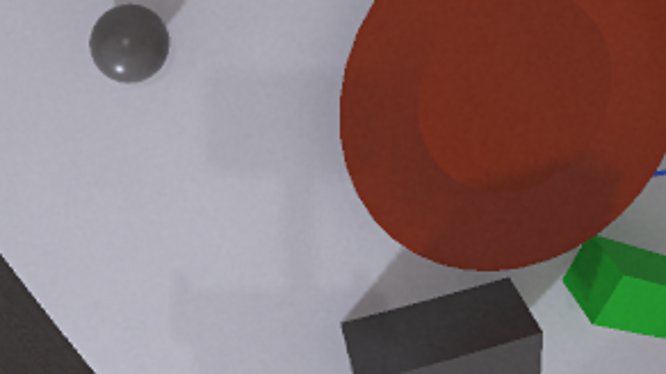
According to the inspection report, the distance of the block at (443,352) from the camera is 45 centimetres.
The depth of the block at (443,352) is 45 centimetres.
